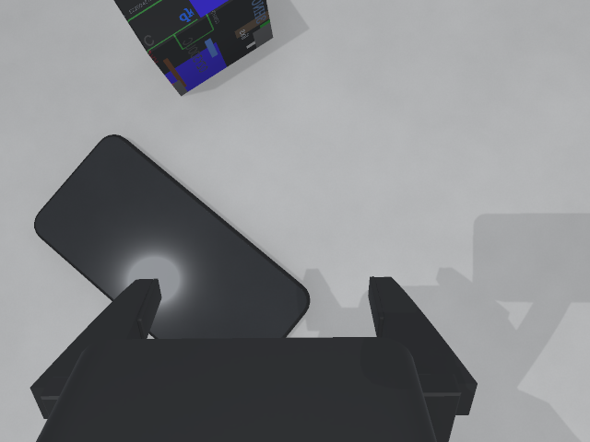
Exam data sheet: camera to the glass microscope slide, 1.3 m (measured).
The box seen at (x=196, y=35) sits 0.23 m from the camera.
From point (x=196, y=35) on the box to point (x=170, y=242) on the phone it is 0.11 m.
